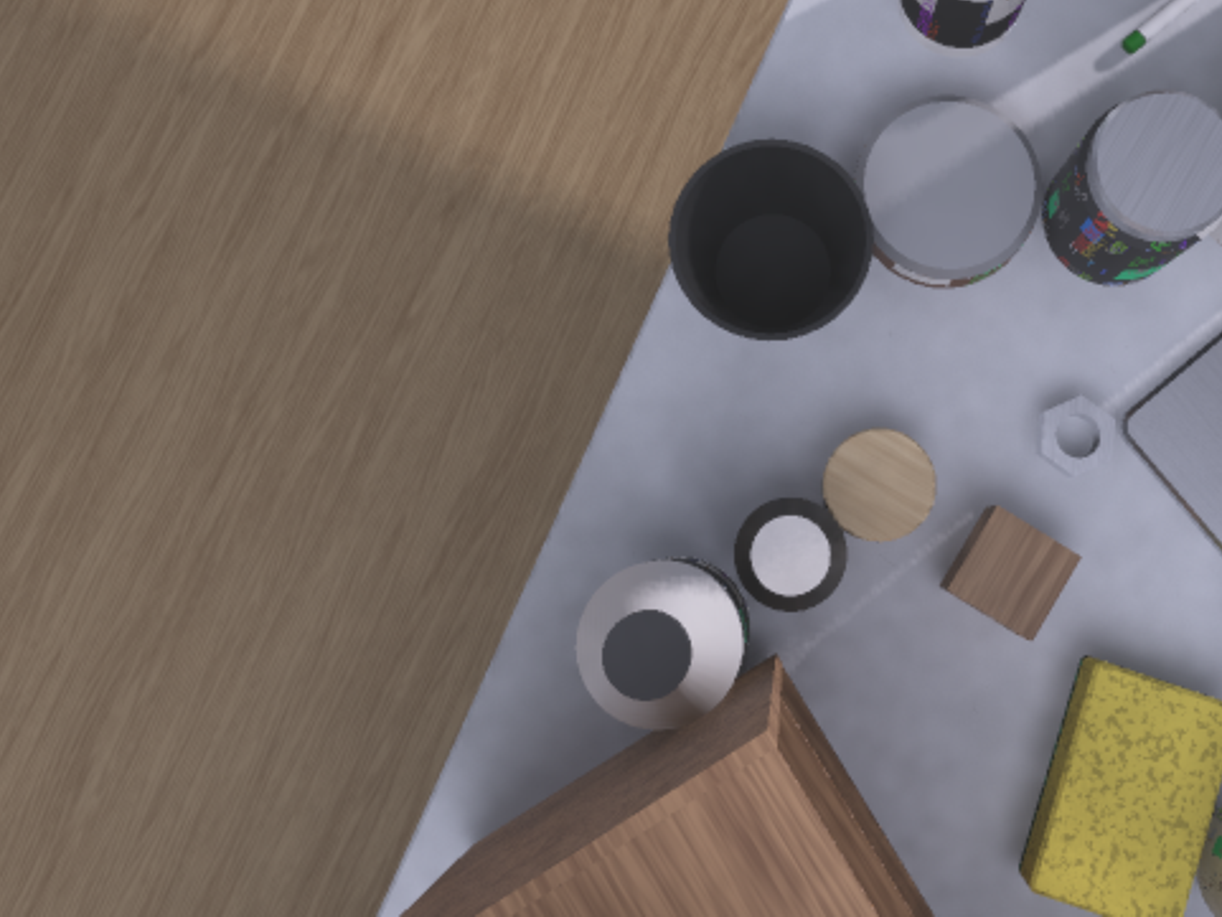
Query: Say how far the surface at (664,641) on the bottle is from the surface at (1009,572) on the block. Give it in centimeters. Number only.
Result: 19.9
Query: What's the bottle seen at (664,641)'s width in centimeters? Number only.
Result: 6.2
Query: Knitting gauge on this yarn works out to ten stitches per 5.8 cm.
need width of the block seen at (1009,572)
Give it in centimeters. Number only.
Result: 4.6
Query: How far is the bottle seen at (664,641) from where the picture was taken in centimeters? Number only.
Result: 55.3
